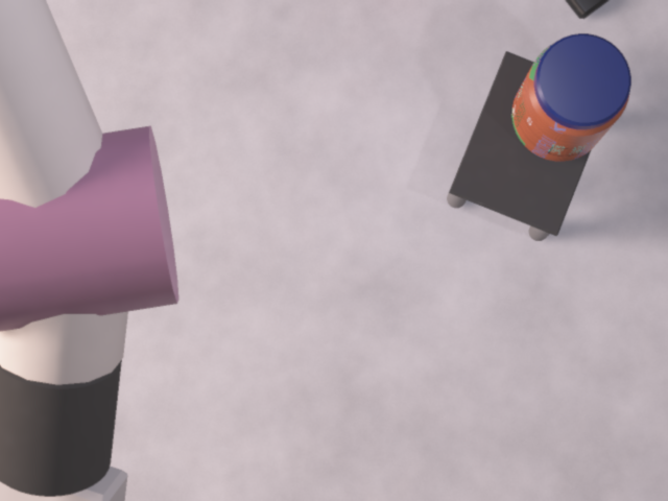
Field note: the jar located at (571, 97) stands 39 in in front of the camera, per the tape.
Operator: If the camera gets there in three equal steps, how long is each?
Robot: 13 in
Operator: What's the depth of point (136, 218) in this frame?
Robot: Around 28.9 in
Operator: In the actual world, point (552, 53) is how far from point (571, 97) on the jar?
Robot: Around 1.1 in
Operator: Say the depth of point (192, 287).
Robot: Around 44.9 in
